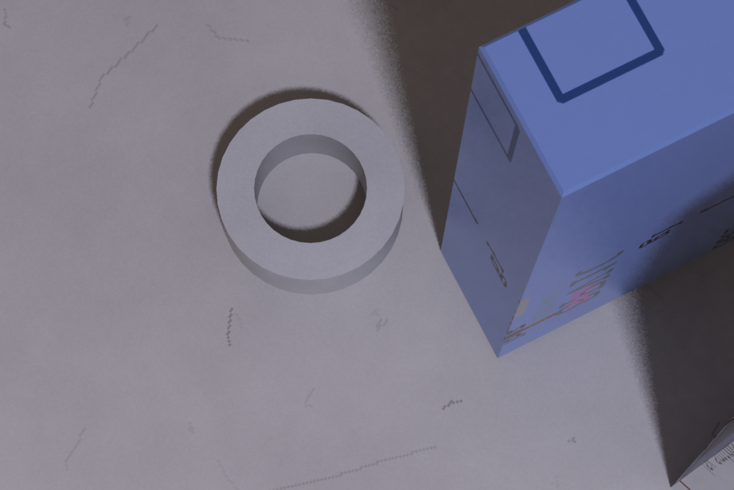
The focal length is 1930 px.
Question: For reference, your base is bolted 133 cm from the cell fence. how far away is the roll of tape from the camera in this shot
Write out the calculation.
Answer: Real span ~ 5.3 cm
Edge pixels: (222, 219), (402, 172)
Span in pixels = sqrt((402 - 222)**2 + (219 - 172)**2) = 186 px
Distance from the camera = focal length * real span / span in pixels = 1930 * 5.3 / 186 = 55.0 cm
